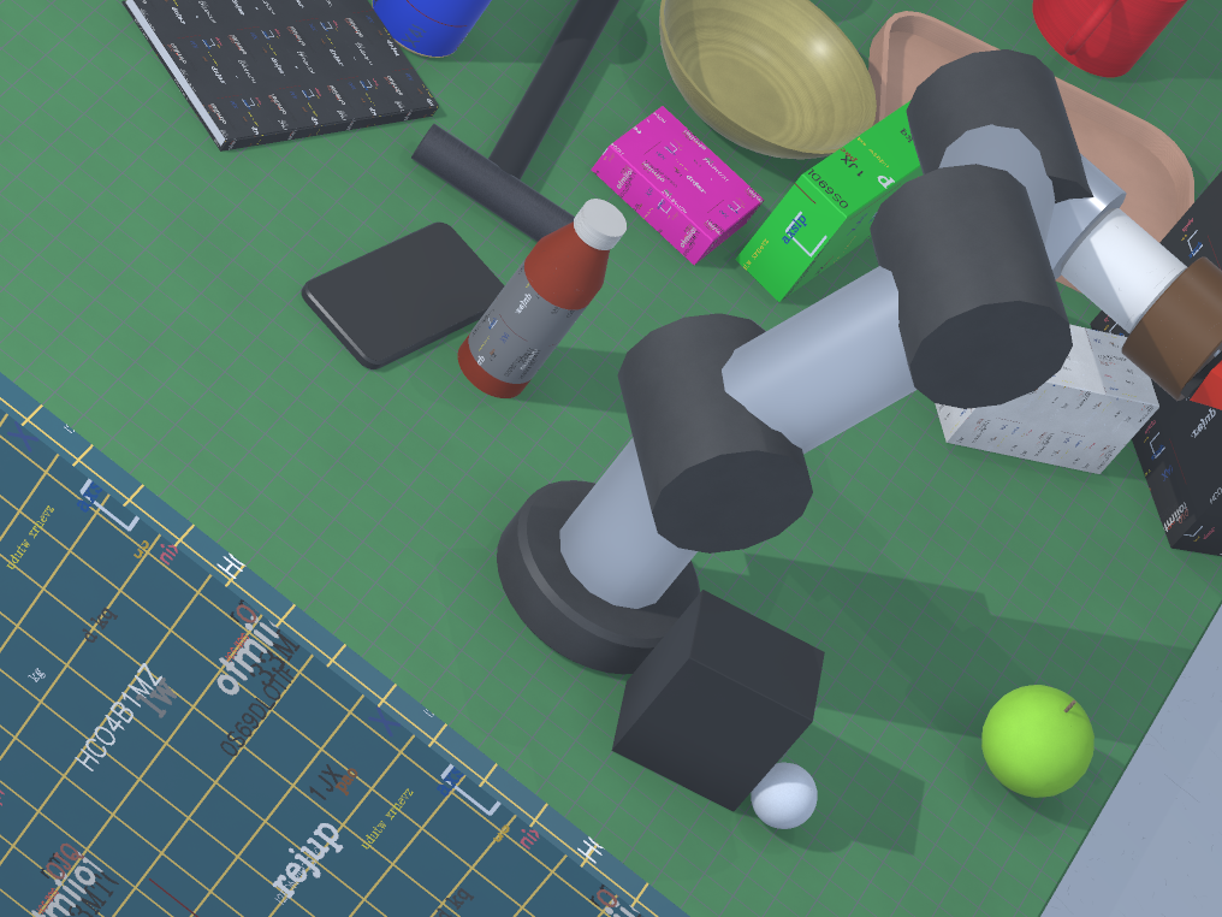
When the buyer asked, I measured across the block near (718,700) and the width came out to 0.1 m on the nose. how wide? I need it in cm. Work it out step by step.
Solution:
Actual size = 10.0 cm (from the question)
Answer: 10.0 cm
